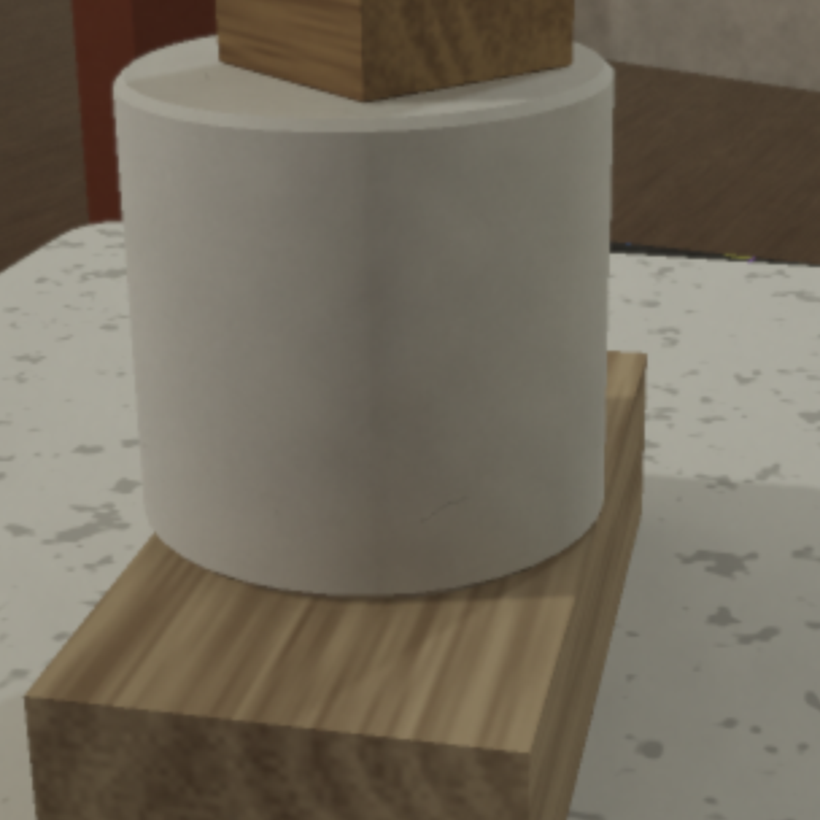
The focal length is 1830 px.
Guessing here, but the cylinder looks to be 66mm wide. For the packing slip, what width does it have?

Close to 60mm.

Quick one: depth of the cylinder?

Approximately 212mm.

